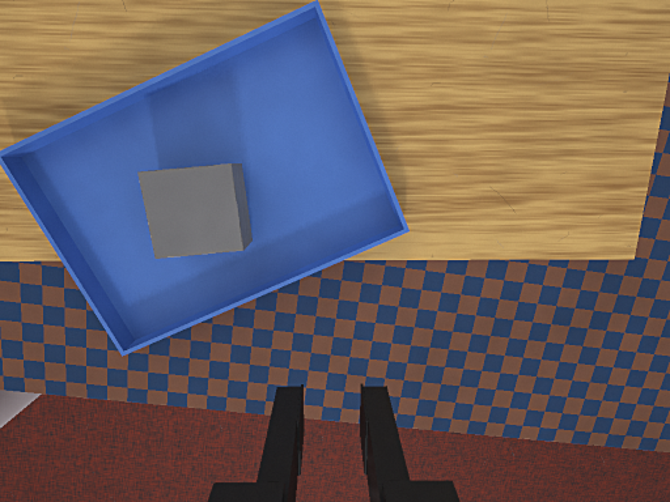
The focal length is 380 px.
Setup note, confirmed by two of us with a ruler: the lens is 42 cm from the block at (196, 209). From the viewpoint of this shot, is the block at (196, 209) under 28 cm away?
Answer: no
